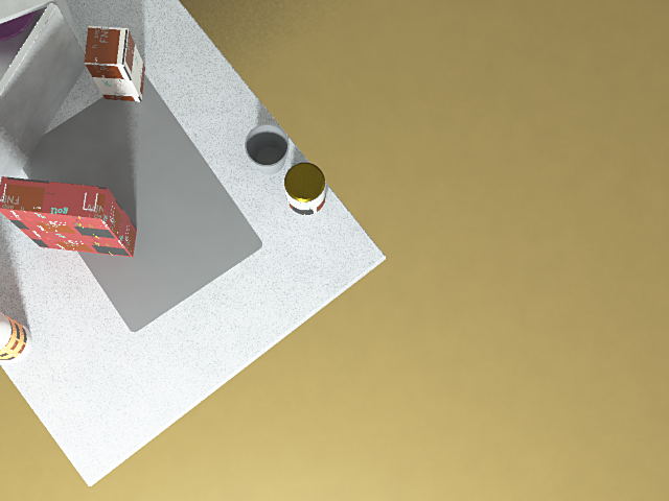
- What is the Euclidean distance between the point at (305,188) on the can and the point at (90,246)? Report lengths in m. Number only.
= 0.41
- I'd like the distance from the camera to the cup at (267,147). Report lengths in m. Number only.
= 2.38
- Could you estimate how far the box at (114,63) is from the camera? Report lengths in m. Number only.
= 2.21
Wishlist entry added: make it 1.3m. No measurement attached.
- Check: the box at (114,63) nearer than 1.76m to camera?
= No
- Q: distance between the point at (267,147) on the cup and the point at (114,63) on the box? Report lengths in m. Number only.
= 0.34
